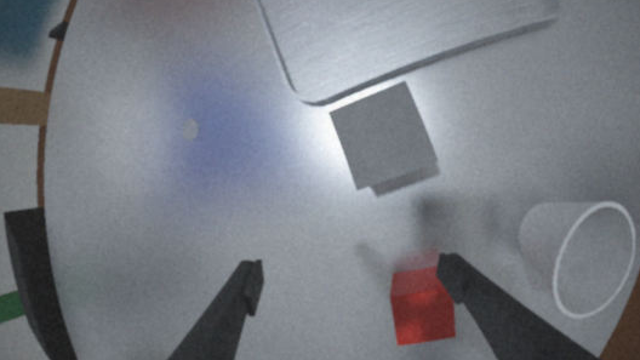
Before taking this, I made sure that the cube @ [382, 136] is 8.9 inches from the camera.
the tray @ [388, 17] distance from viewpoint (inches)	11.1
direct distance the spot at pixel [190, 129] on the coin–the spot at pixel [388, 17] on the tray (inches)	12.4
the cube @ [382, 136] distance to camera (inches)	8.9
